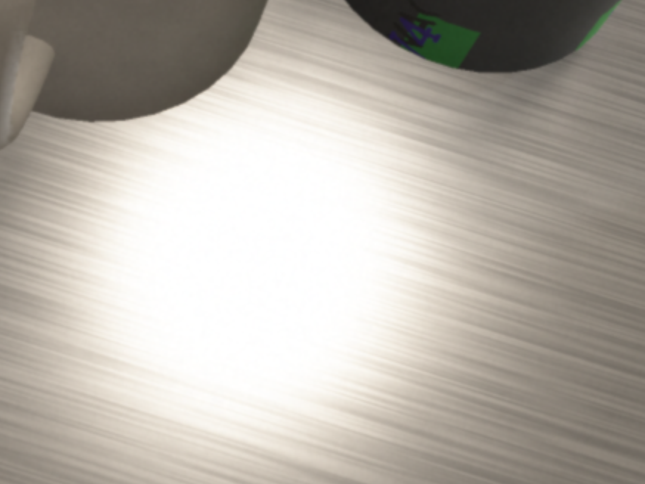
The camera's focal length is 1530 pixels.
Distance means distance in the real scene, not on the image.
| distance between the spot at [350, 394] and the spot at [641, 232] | 8.6 cm. |
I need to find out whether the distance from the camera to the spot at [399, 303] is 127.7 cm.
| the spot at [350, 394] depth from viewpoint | 34.2 cm. |
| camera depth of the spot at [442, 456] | 34.1 cm. |
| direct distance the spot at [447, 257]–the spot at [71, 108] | 9.4 cm. |
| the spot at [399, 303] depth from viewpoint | 35.4 cm. |
